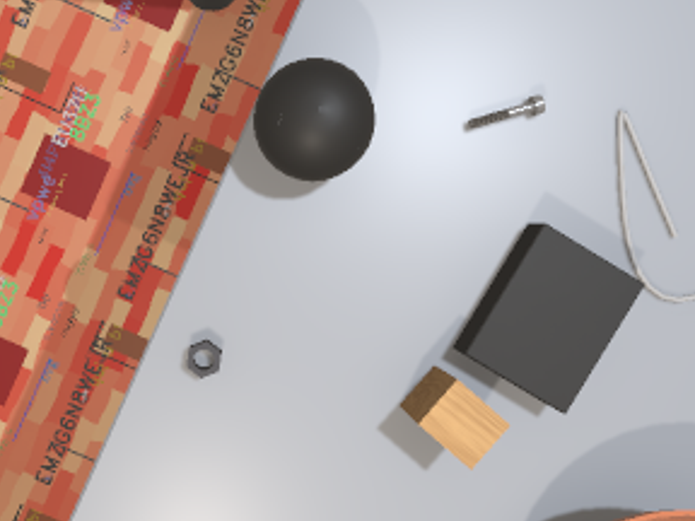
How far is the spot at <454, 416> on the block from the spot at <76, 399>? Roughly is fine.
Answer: The distance is about 0.82 meters.
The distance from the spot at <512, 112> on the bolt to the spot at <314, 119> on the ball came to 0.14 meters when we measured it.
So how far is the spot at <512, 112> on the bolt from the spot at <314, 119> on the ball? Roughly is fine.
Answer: Straight line: 0.14 meters.
